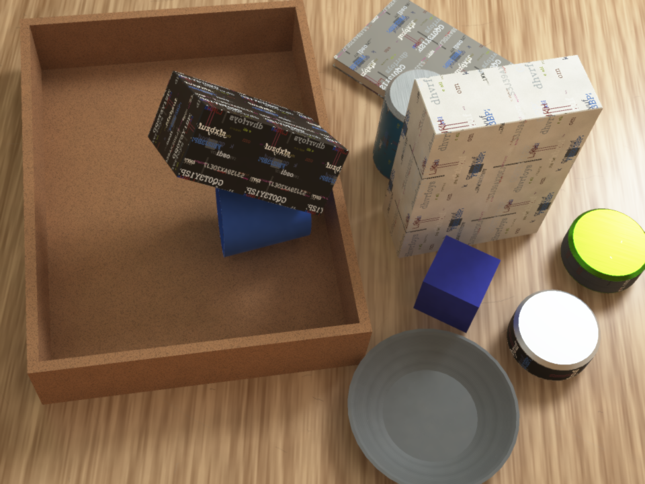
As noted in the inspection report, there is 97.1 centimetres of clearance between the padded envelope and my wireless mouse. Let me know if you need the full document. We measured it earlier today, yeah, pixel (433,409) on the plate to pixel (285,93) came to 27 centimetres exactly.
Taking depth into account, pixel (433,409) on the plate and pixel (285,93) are 27 centimetres apart.
